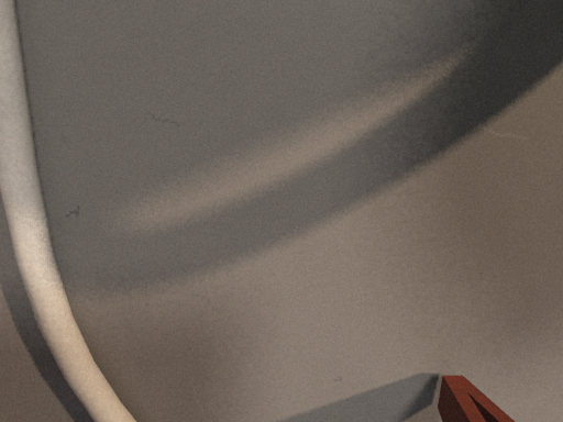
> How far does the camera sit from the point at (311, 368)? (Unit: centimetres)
10.5cm
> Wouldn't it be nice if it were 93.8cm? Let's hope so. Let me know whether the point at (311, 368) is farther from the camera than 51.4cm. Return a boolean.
False
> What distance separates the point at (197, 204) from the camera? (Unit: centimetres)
9cm
